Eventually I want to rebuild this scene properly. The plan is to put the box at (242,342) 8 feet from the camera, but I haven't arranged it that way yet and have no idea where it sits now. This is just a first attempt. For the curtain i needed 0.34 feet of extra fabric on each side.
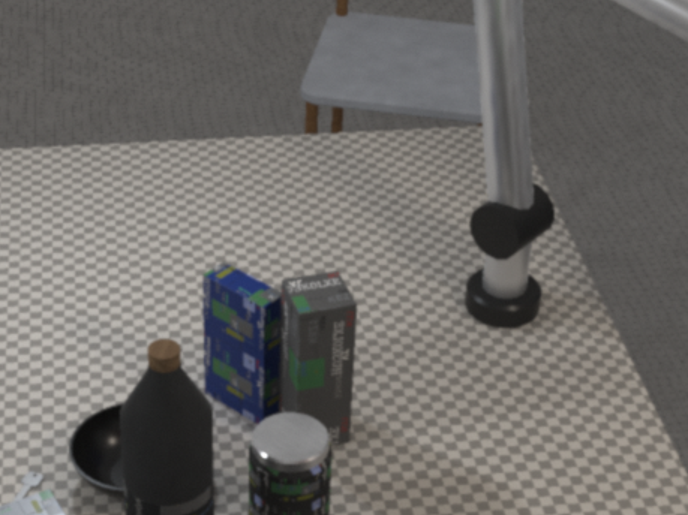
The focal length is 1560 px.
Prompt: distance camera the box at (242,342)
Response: It's about 6 feet away.

